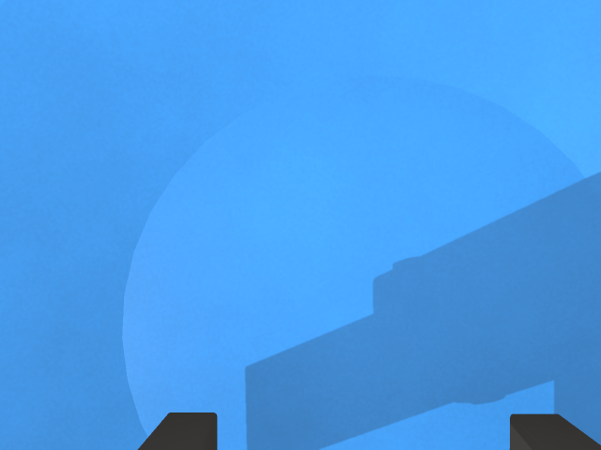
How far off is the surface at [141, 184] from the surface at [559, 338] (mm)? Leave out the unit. 91
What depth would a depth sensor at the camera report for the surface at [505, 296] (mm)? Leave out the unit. 121
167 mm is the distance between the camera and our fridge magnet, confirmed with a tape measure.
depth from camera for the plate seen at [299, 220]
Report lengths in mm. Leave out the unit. 122
